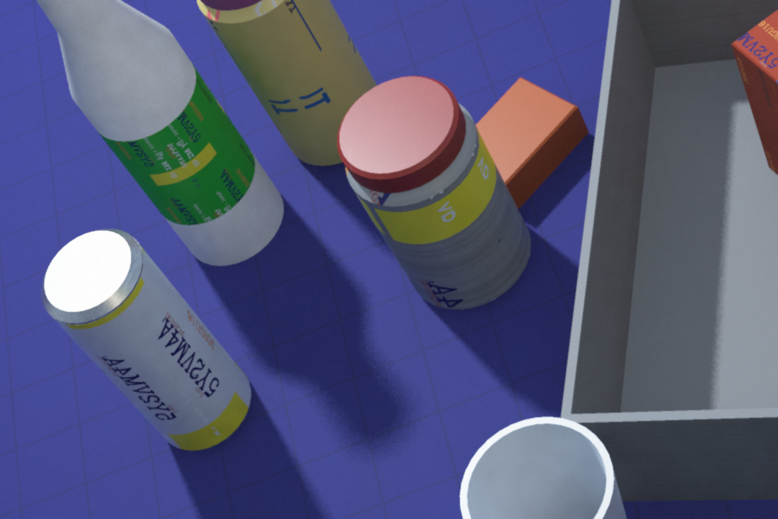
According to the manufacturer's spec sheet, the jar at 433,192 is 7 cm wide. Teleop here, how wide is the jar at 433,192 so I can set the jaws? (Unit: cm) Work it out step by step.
Real size = 7.0 cm (your figure)
There's nothing to calculate: the width is 7.0 cm.
